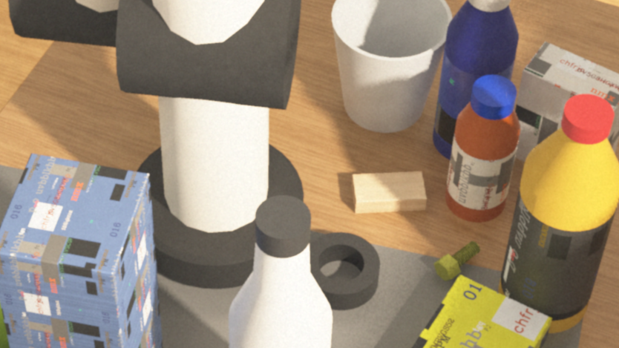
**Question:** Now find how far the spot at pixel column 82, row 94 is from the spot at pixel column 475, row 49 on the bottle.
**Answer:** 31.5 cm.

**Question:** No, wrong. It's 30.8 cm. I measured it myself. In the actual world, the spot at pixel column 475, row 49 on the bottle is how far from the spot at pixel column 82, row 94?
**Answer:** 30.8 cm.

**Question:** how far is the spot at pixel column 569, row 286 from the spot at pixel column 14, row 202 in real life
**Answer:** 36.9 cm.

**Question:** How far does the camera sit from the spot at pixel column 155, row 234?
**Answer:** 103.4 cm.

